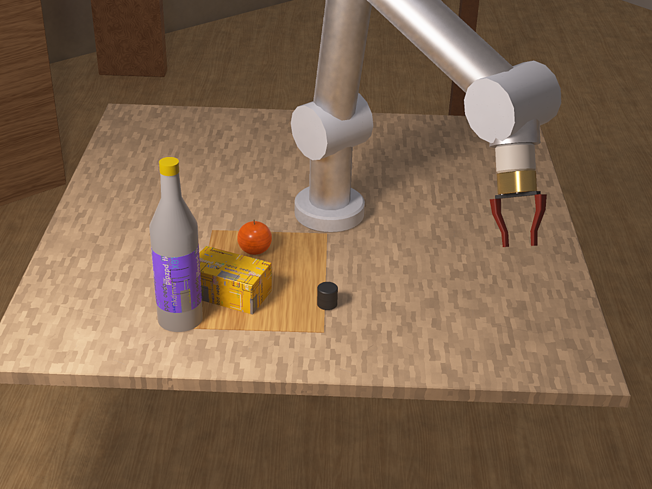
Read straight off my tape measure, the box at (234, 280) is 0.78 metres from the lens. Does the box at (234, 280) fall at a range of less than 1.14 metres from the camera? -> yes
